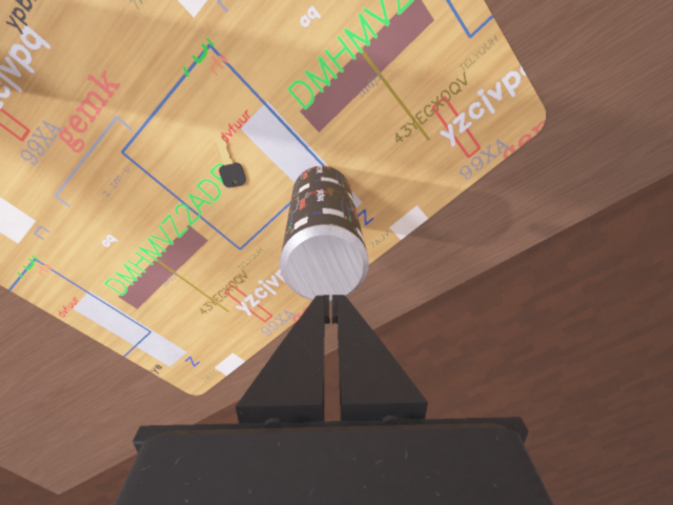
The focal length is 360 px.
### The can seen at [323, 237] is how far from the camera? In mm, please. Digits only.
198

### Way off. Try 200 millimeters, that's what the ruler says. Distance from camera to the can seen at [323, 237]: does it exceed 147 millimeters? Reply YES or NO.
YES

